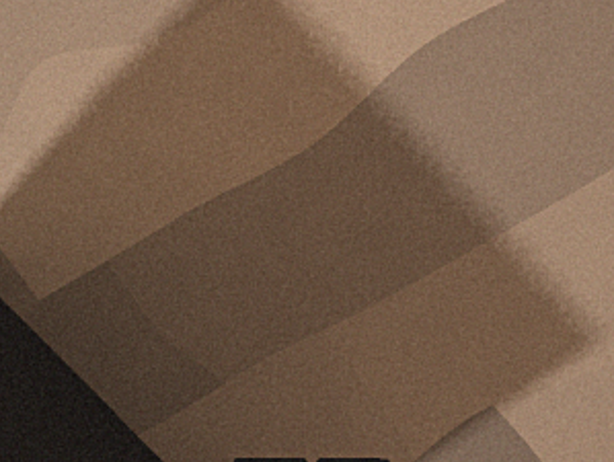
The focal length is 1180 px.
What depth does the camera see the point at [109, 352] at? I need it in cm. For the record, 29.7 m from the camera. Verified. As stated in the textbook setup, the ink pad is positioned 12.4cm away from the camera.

29.7 m can't be right. It looks like about 29.7cm.

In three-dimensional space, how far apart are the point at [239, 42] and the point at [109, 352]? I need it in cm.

8.8cm

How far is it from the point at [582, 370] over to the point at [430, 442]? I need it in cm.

4.1cm

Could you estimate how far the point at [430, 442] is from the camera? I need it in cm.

28.8cm

